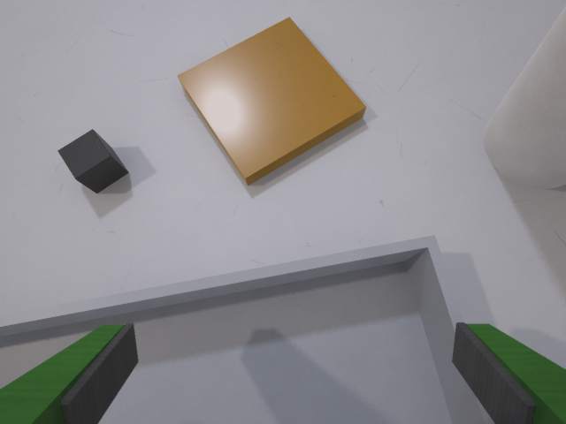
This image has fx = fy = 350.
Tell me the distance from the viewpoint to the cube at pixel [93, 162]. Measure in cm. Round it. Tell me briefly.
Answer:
Somewhere near 15 cm.
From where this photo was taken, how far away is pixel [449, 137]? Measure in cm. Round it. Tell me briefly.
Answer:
Estimated at 17 cm.
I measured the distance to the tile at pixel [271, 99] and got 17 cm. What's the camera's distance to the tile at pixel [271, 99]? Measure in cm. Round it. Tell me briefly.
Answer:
17 cm.
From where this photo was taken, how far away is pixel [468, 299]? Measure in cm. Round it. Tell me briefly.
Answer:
Depth: 15 cm.
